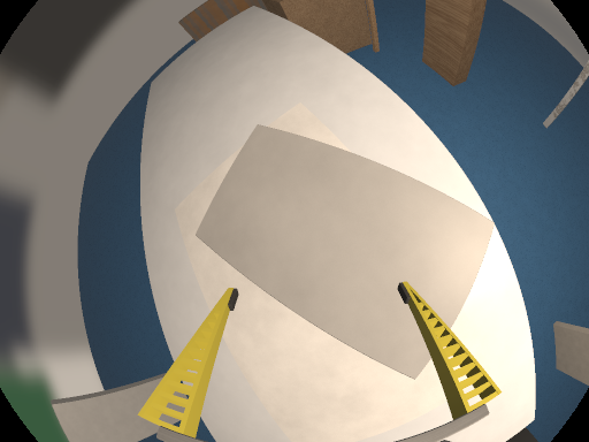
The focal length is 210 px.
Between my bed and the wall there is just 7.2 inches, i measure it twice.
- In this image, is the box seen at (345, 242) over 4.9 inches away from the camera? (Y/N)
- Y.
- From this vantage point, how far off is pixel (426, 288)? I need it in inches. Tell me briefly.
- It's 5.1 inches away.
